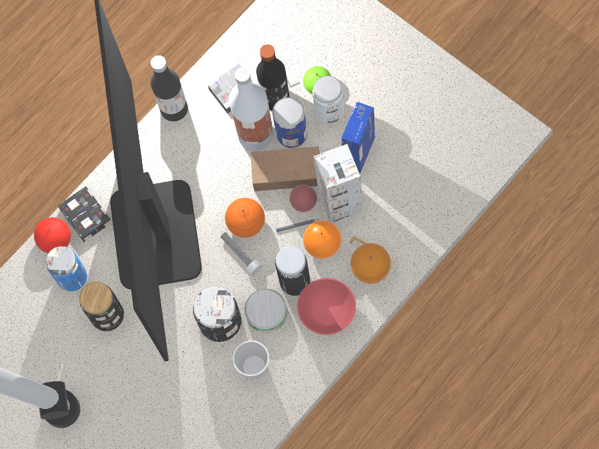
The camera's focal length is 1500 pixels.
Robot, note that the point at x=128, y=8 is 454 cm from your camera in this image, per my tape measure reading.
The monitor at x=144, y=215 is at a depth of 324 cm.
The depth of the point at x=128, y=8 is 454 cm.
